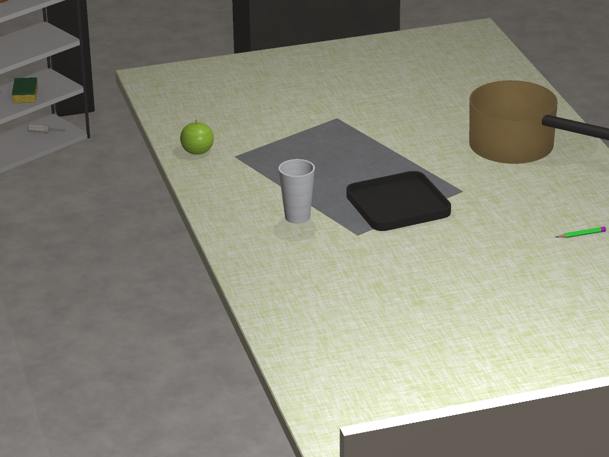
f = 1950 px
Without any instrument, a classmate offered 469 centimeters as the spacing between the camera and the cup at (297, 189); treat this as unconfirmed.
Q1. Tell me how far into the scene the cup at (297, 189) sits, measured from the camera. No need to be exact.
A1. 352 centimeters

